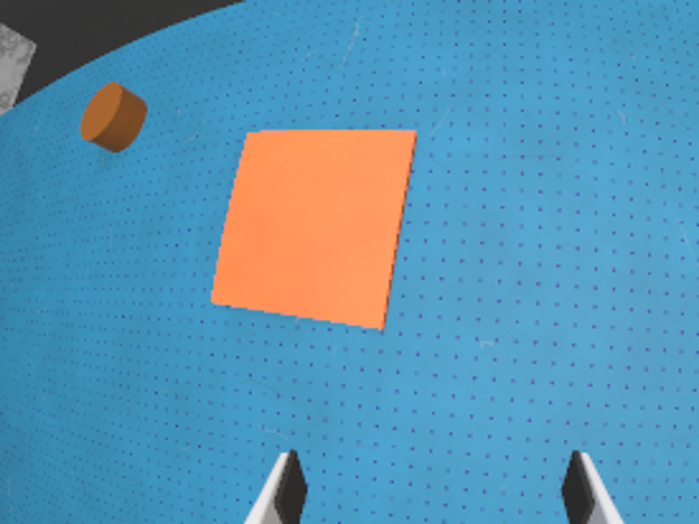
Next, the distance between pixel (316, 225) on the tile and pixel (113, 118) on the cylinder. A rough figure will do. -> Looks like 20 centimetres.
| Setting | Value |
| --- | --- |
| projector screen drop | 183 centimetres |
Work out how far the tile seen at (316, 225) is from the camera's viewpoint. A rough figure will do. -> Somewhere near 24 centimetres.
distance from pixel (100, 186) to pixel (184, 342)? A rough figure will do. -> ~17 centimetres
